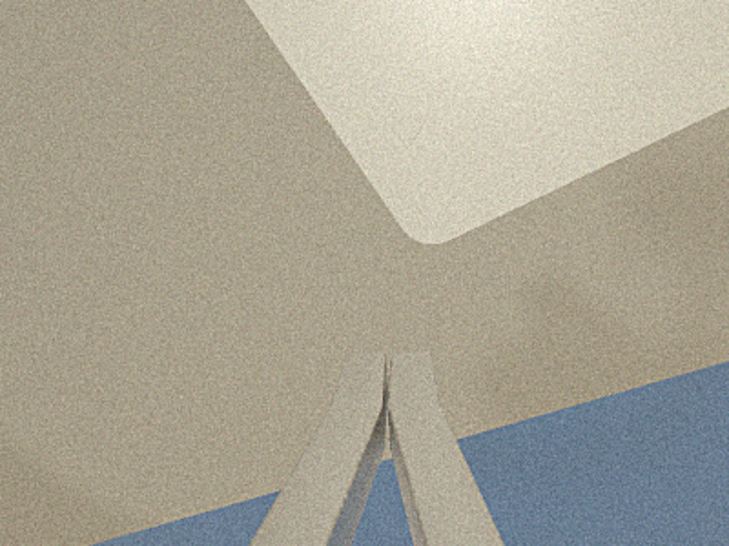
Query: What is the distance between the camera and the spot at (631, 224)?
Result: 37.1 cm
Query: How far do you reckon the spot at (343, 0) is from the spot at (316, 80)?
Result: 3.7 cm
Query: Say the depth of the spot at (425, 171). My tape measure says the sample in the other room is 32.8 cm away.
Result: 35.9 cm
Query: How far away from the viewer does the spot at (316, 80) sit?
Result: 33.6 cm
